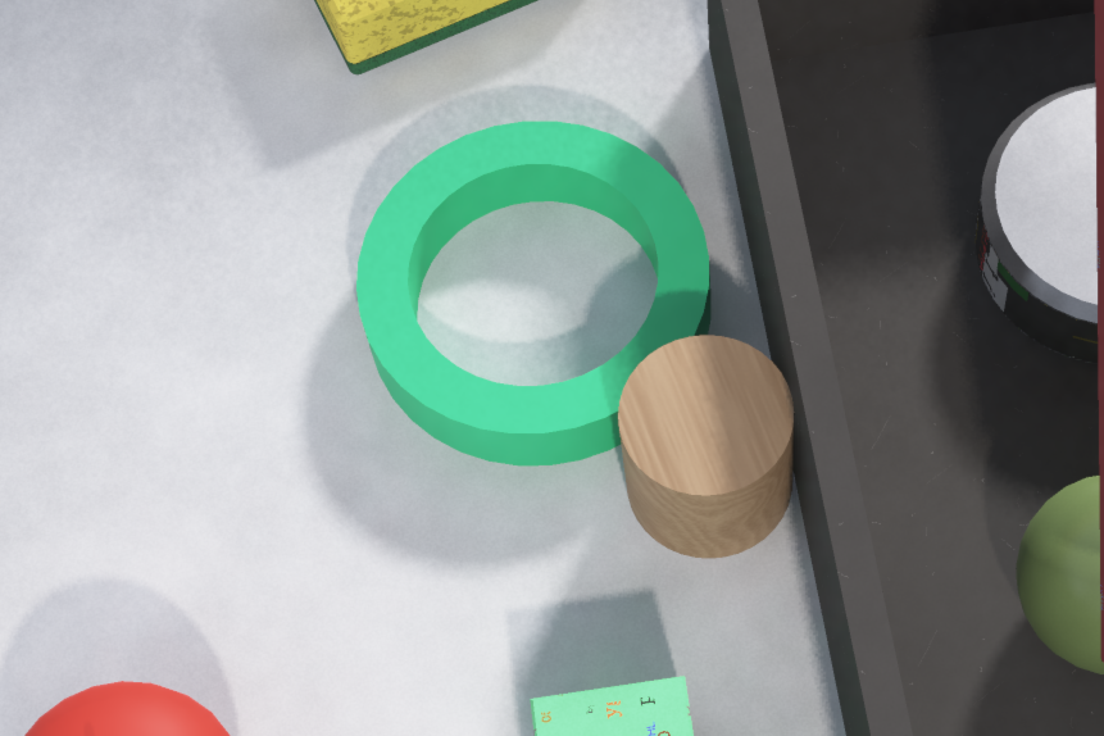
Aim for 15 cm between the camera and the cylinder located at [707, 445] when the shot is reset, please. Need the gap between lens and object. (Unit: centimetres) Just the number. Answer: 74.8
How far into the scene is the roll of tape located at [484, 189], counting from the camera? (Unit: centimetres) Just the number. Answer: 82.3
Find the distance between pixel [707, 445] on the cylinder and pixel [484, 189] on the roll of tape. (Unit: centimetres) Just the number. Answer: 12.9
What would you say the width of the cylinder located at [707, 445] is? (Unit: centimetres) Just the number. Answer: 4.8
